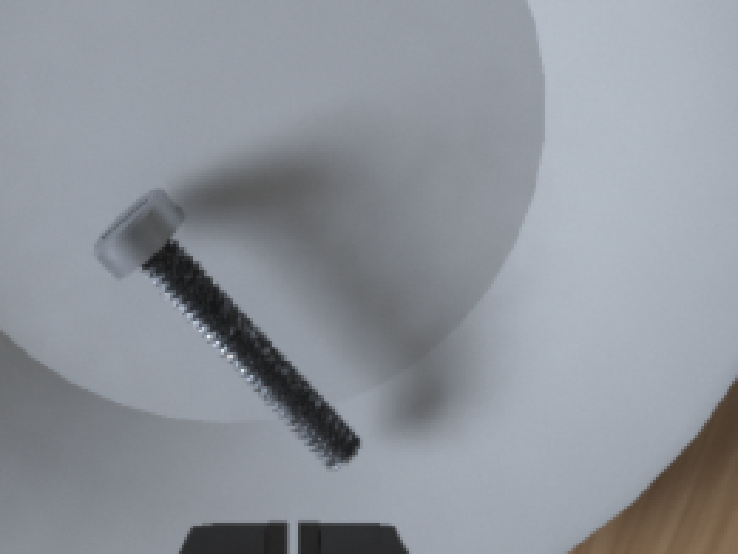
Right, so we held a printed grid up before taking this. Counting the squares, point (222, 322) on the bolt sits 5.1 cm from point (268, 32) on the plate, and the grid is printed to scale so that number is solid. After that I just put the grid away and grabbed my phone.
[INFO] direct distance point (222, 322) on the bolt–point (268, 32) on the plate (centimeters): 5.1
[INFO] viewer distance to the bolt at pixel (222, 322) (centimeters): 24.9
